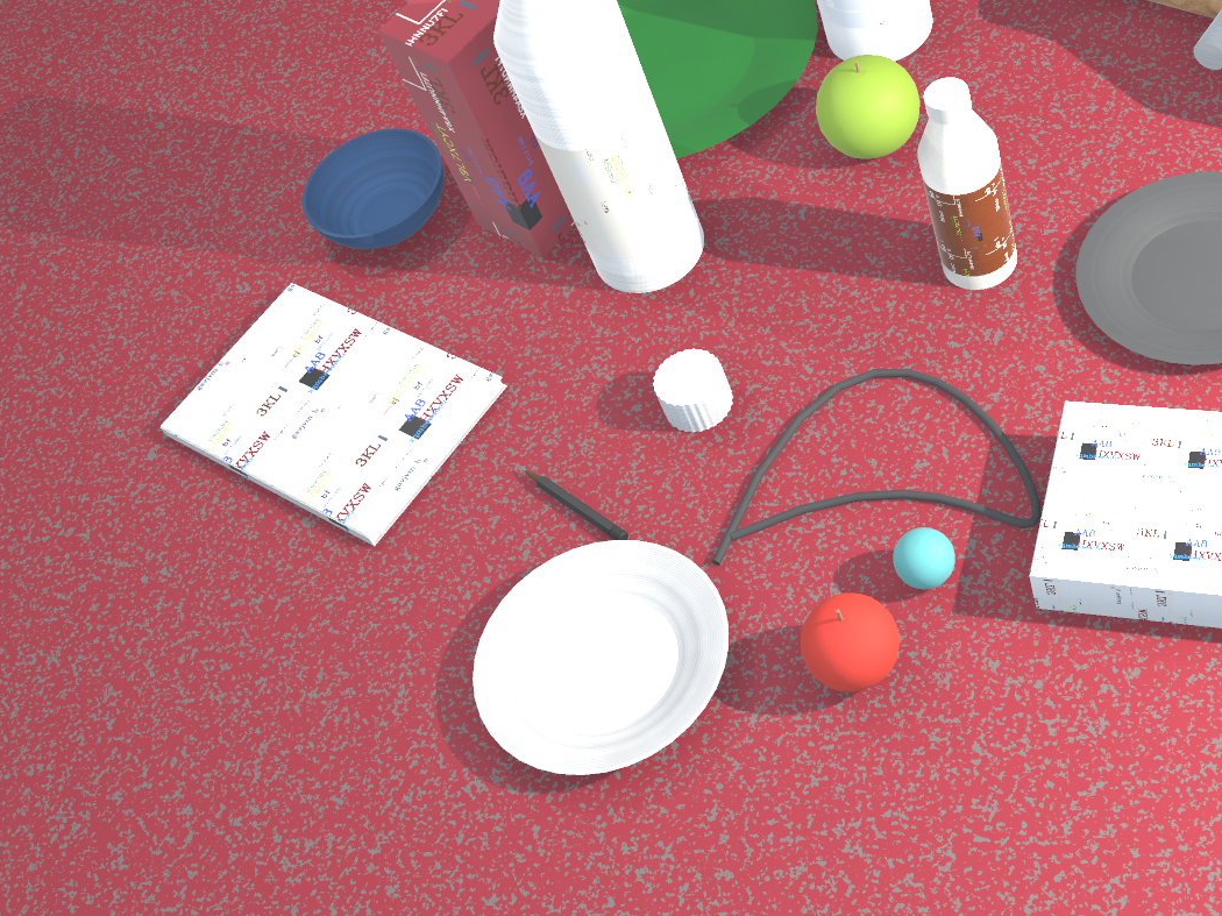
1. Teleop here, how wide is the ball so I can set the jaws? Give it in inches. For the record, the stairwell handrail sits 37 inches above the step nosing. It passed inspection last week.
1.5 inches
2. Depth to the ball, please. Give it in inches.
45.9 inches
